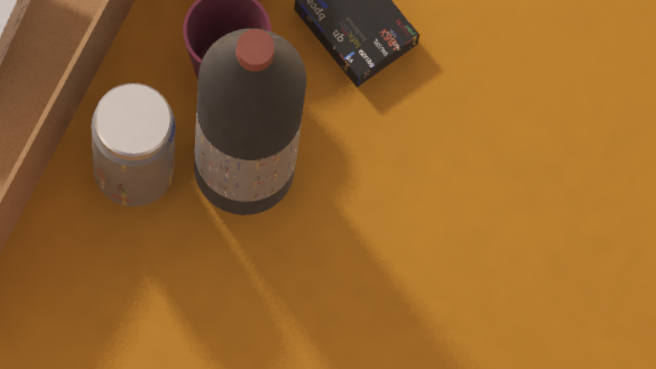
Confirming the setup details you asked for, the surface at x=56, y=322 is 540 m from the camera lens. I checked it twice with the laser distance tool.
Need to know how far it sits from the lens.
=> 540 m can't be right. It looks like about 3.14 m.
